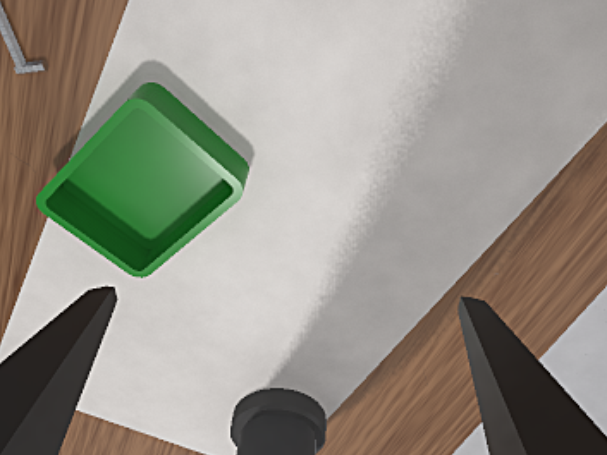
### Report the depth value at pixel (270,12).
29.4 cm.

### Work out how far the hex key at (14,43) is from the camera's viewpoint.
31 cm.

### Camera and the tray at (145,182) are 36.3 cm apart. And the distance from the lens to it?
36.3 cm.

